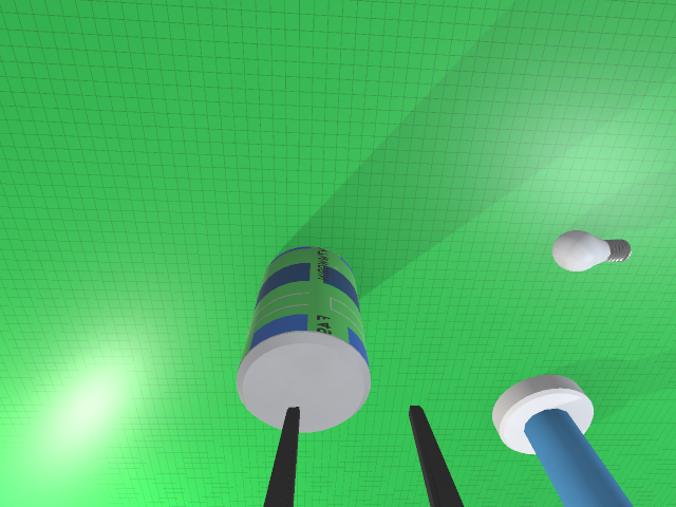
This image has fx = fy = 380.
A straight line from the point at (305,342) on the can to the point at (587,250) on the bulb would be 21.2 cm long.
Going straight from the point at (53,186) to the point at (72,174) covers 1.7 cm.
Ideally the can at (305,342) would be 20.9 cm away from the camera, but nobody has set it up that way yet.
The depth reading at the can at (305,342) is 19.1 cm.
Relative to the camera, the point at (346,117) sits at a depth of 24.8 cm.
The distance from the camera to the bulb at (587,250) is 26.7 cm.
